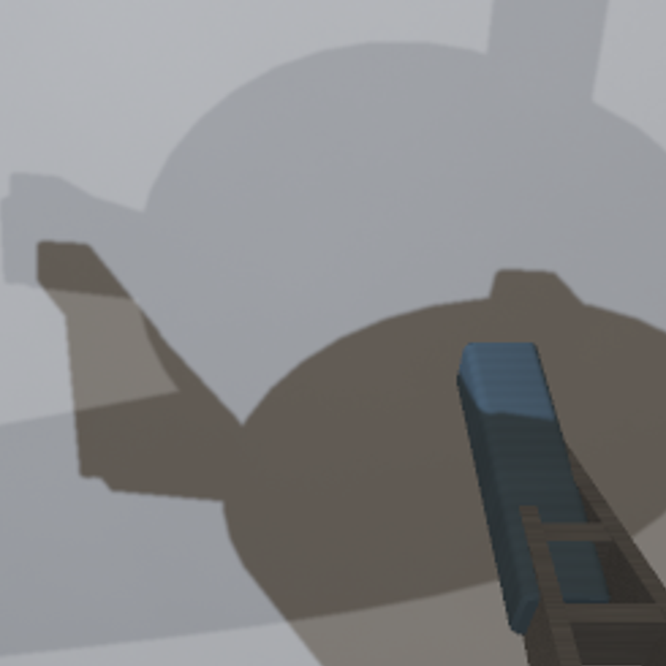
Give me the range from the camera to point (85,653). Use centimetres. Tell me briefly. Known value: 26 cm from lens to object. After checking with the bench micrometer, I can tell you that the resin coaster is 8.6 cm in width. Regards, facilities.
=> Based on your figure, 26 cm.
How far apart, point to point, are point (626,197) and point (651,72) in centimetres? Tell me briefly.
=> Straight line: 2.2 cm.
